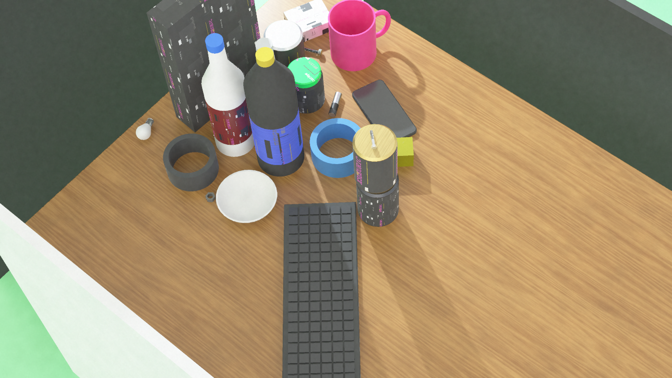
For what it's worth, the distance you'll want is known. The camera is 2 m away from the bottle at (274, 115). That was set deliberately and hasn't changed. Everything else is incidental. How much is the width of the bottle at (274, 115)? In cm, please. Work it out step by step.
Distance from the camera ≈ 200.0 cm (your figure)
Opposite edges: (249, 115), (298, 108)
Apparent size = √((298 - 249)² + (115 - 108)²) = 49 px
Focal length ≈ 1170 px
Physical size = distance from the camera · apparent size / focal length = 200.0 · 49 / 1170 = 8.4 cm
